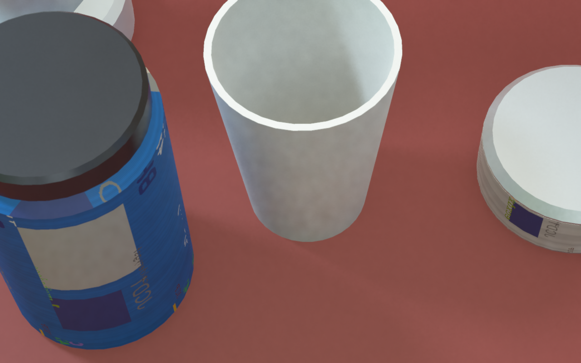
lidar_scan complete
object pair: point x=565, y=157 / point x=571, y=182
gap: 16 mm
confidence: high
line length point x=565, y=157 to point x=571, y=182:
16 mm.
